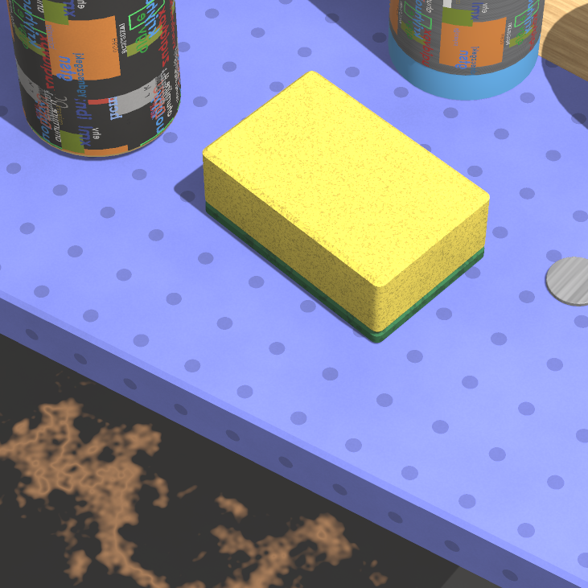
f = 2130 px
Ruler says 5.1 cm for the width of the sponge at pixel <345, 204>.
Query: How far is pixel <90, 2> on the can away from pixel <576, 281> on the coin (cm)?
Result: 15.6 cm
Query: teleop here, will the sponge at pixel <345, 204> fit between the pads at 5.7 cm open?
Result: Yes
